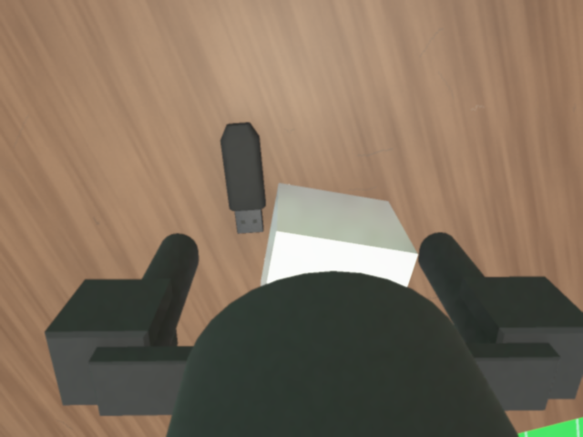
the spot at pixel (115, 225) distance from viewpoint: 21 cm
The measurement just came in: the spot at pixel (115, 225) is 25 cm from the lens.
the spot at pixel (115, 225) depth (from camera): 25 cm
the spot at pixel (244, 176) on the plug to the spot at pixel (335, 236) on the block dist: 6 cm
